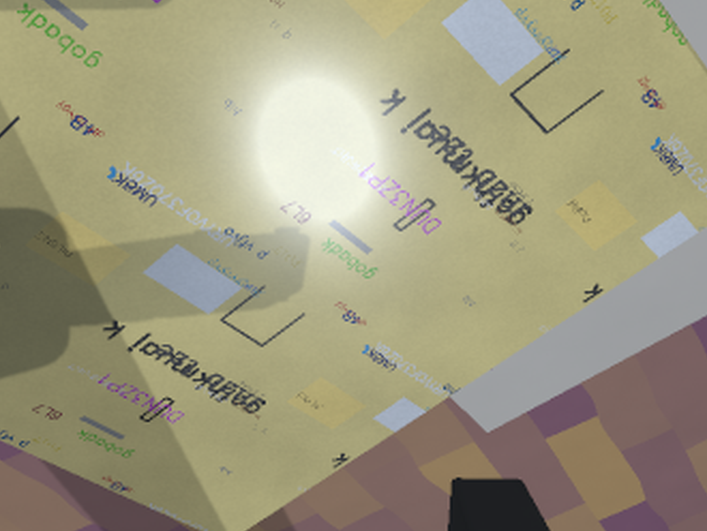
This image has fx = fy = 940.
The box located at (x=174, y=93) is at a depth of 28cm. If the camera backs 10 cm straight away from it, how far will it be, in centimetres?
38 cm
